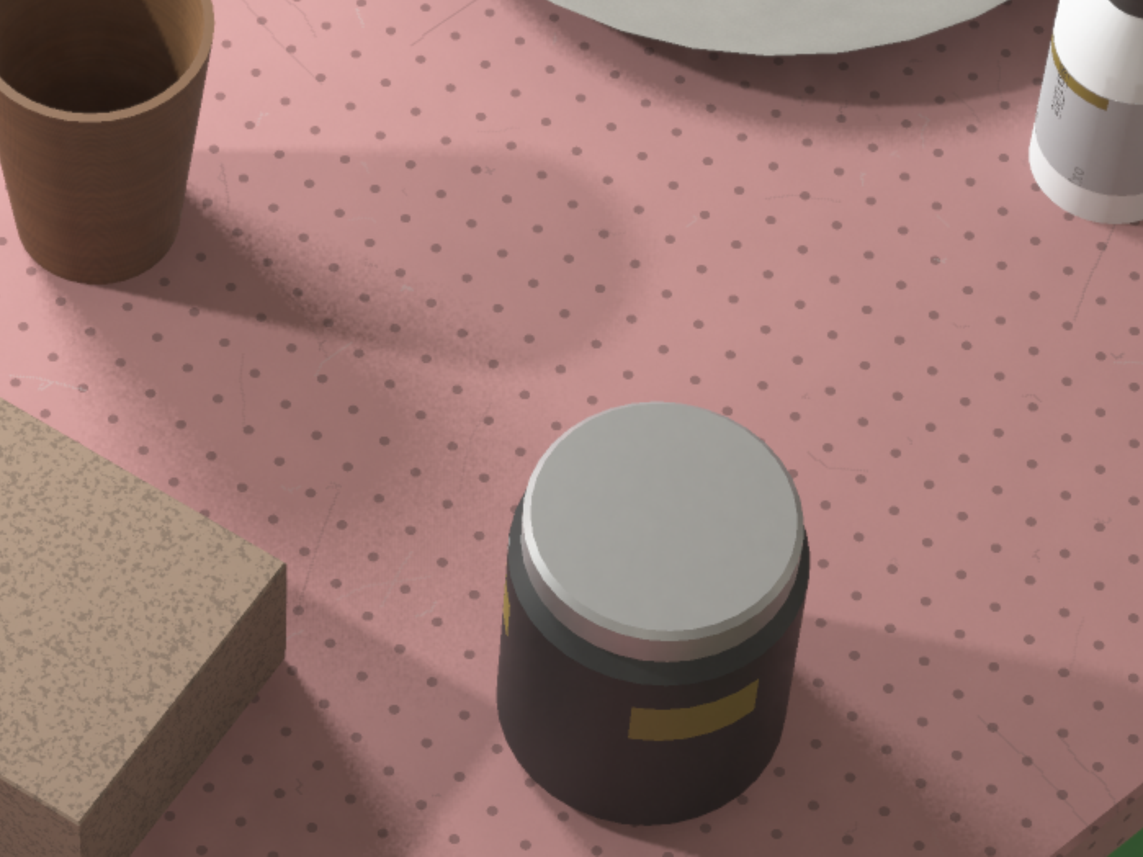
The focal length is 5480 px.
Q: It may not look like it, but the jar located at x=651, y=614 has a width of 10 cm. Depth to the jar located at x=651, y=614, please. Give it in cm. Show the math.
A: Real size ≈ 10.0 cm (from the question)
Opposite edges: (505, 601), (800, 625)
Apparent size = √((800 - 505)² + (625 - 601)²) = 296 px
Depth = focal length · real size / apparent size = 5480 · 10.0 / 296 = 185.1 cm
